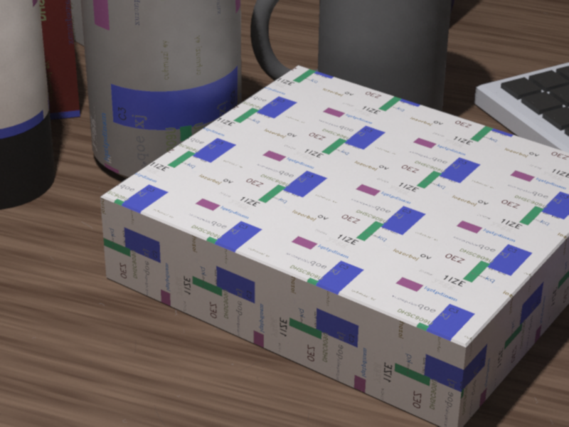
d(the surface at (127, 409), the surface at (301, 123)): 0.18 m
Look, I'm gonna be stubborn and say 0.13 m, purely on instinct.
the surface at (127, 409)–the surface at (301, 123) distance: 0.18 m
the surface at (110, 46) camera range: 0.65 m
